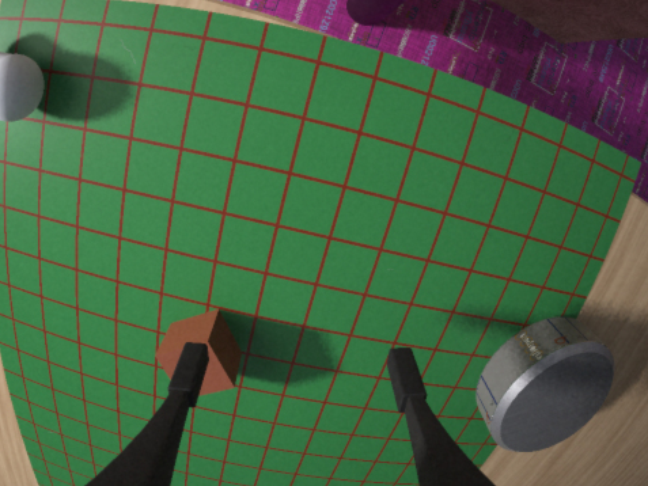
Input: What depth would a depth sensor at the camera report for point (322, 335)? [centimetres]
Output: about 20.5 cm
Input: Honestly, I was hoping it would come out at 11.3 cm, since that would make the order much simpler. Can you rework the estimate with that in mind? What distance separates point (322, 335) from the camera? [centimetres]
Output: about 20.5 cm
